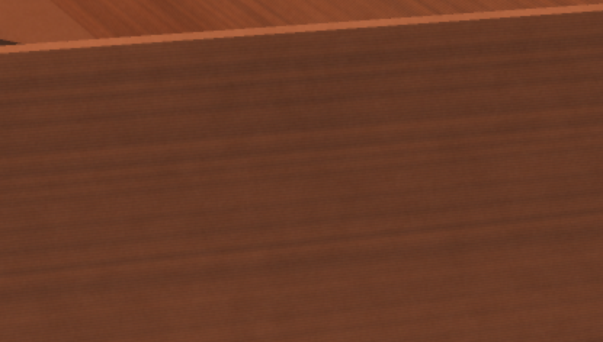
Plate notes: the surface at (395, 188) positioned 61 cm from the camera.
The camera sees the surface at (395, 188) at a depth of 61 cm.
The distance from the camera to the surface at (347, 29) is 59 cm.
